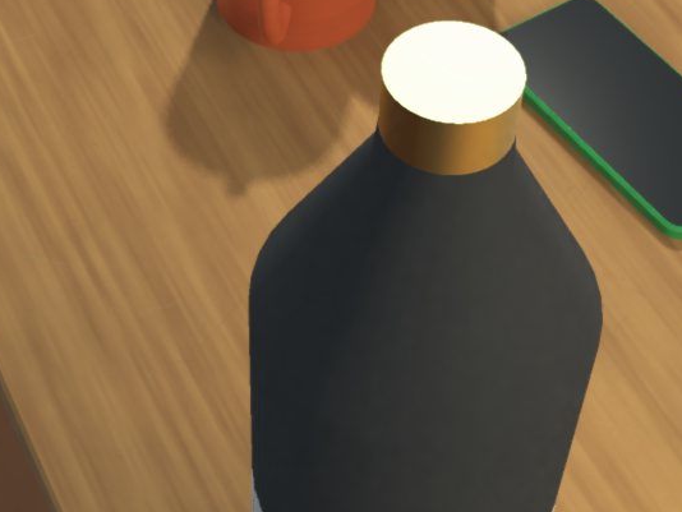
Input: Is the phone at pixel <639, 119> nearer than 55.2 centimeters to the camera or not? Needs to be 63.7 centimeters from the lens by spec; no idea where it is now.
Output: No
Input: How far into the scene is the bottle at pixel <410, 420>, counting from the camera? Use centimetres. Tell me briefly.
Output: 36.3 centimeters, roughly.
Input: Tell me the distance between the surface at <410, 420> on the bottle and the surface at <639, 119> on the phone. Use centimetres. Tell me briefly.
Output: About 41.6 centimeters.
